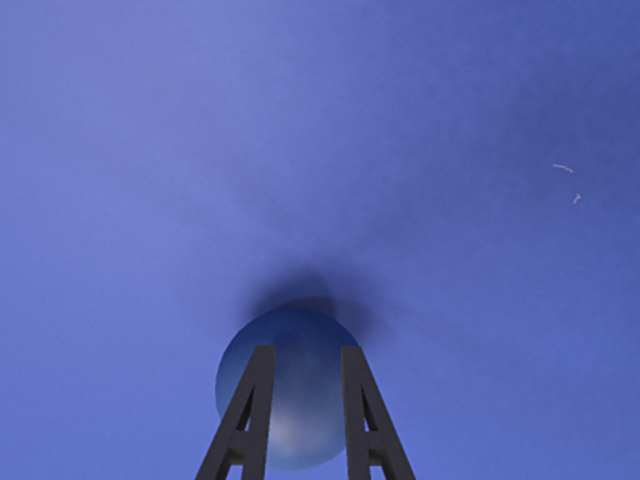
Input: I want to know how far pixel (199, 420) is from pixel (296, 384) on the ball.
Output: Roughly 8.2 centimetres
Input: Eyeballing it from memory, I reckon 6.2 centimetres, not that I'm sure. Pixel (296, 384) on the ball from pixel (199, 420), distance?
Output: Roughly 8.2 centimetres
